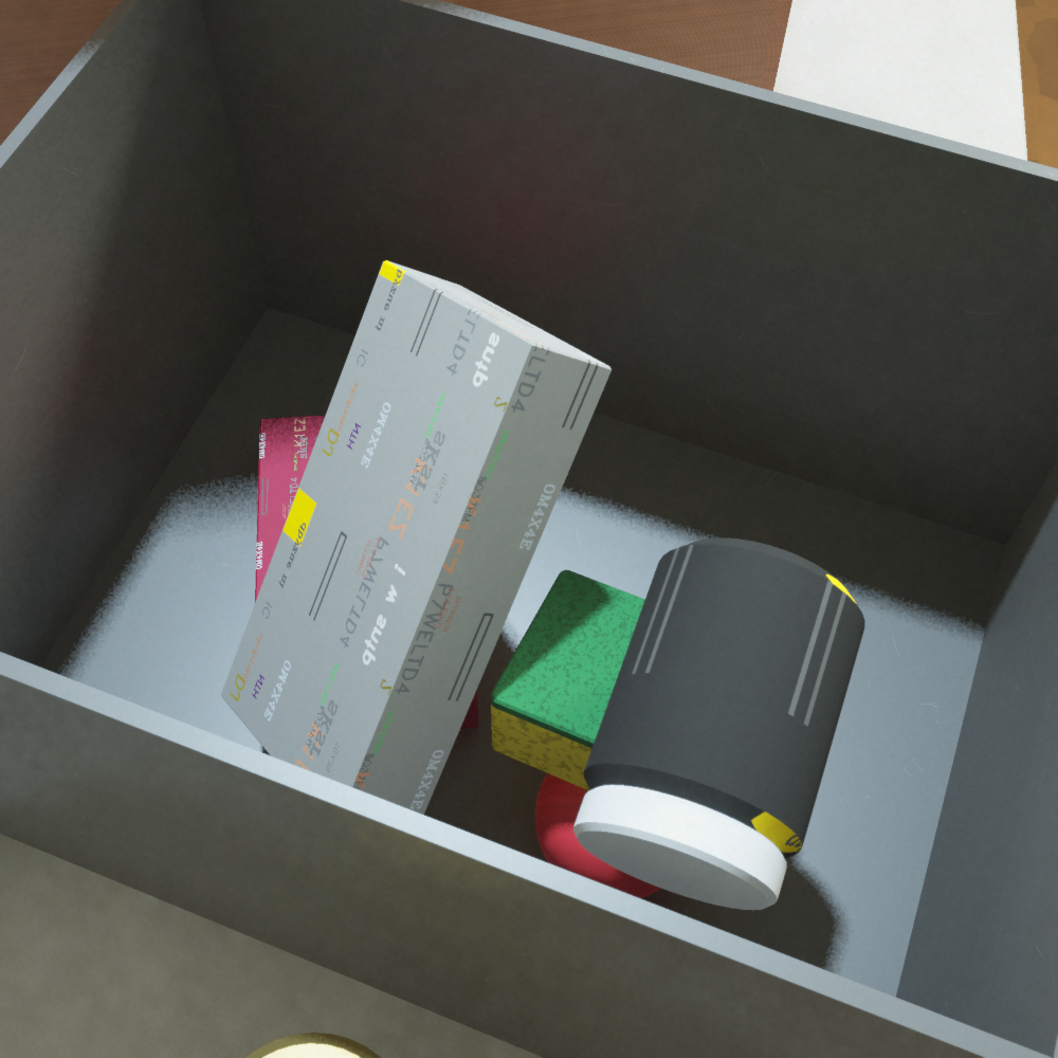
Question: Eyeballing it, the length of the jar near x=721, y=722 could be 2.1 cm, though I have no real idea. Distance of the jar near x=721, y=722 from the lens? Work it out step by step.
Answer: Real span ≈ 11.6 cm
Endpoints: (666, 889), (779, 549)
Span in the image = √((779 - 666)² + (889 - 549)²) = 358 px
Focal length ≈ 1380 px
Distance = focal length · real span / span in the image = 1380 · 11.6 / 358 = 44.7 cm
